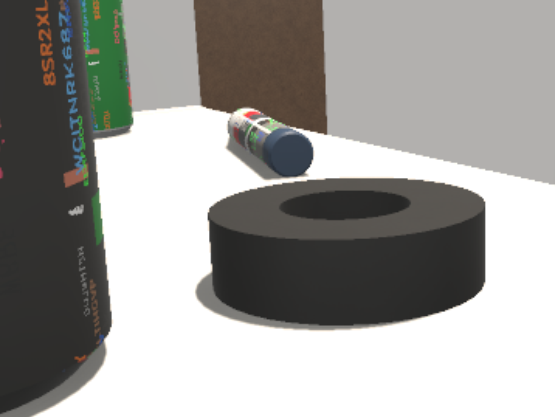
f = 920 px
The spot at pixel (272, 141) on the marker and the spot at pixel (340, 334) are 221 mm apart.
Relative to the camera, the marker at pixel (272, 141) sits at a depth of 454 mm.
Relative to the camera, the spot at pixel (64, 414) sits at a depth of 204 mm.
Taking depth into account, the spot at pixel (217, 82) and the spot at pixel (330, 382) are 3766 mm apart.
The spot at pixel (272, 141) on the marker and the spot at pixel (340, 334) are 221 mm apart.
